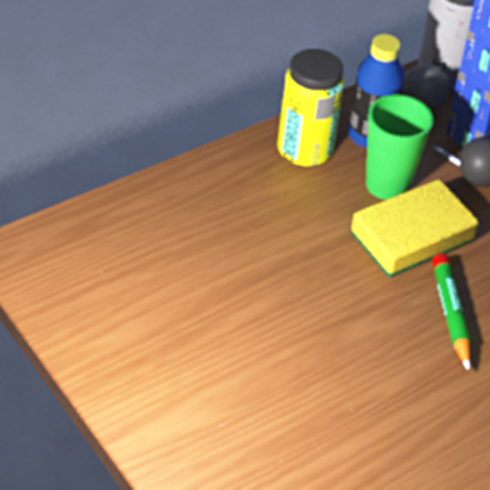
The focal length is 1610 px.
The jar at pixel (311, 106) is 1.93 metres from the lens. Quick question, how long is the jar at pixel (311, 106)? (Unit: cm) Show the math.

Distance = 193.0 cm (from the question)
Edges: (304, 163), (318, 50)
Apparent size = √((318 - 304)² + (163 - 50)²) = 114 px
Real size = distance · apparent size / focal length = 193.0 · 114 / 1610 = 13.7 cm
